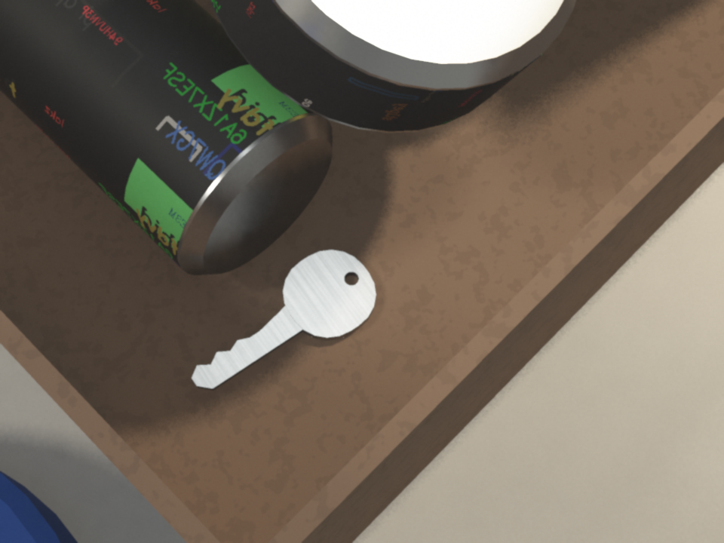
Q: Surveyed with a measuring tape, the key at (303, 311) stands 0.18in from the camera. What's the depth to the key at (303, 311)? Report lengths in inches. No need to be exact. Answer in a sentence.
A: About 12in, going by the photo. Is 0.18in a typo?
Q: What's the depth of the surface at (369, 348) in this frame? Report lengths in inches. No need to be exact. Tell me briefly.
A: 12in, roughly.
